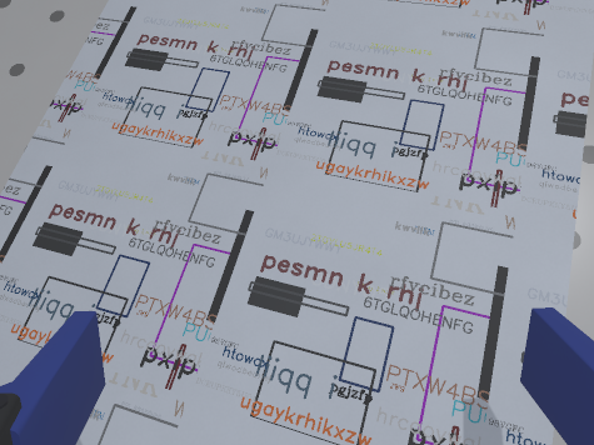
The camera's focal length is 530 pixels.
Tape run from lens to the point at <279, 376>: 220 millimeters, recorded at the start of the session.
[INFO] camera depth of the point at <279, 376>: 220 millimeters
